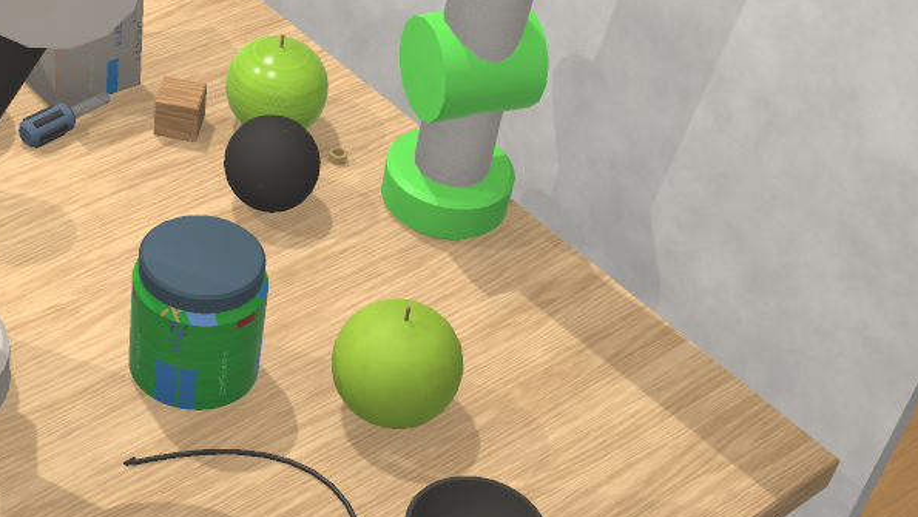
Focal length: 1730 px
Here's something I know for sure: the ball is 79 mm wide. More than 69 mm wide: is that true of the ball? yes
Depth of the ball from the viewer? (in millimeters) 1430 mm
